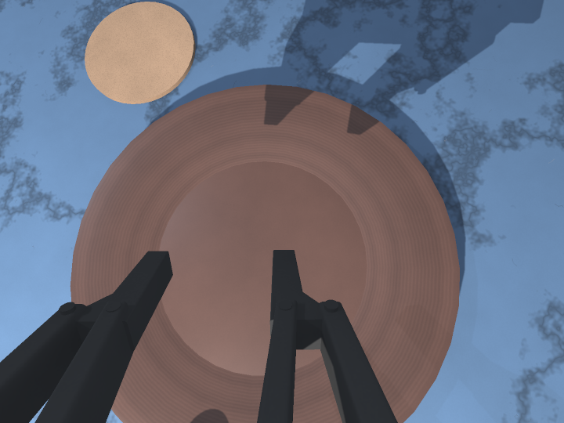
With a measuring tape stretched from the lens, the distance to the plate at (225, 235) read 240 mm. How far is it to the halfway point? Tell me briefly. It works out to 120 mm.
